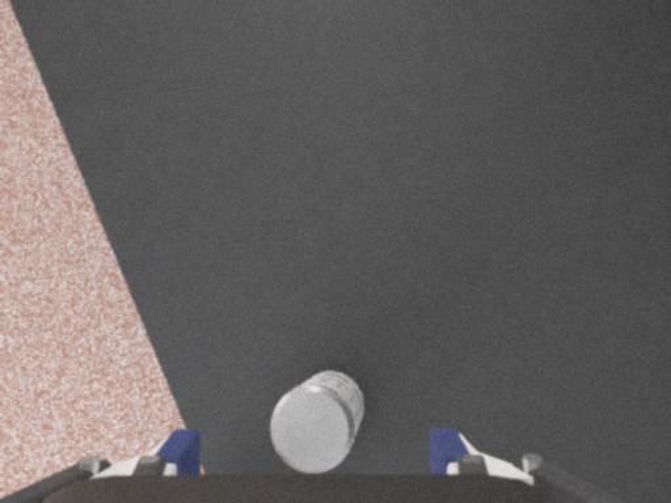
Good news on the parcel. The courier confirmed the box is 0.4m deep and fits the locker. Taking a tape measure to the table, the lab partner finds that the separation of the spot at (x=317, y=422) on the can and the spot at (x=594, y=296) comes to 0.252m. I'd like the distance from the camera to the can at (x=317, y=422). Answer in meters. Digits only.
0.327
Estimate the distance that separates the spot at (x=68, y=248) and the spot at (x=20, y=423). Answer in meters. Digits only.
0.429
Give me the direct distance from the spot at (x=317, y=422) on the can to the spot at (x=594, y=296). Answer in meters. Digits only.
0.252
